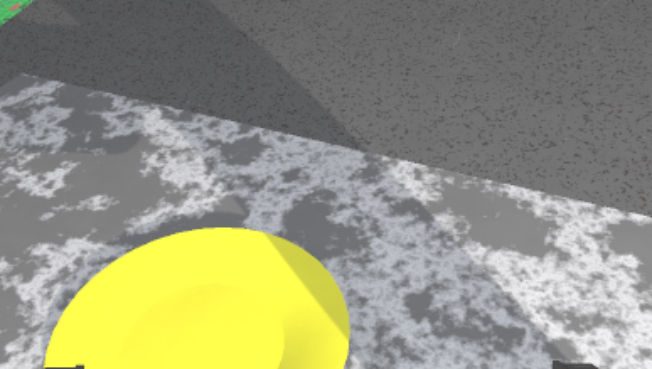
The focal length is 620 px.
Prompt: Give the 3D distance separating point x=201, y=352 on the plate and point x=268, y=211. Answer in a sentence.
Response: Going straight from point x=201, y=352 on the plate to point x=268, y=211 covers 117mm.

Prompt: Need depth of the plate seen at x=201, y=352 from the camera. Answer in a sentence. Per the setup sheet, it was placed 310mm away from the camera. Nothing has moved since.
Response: The depth of the plate seen at x=201, y=352 is 310mm.

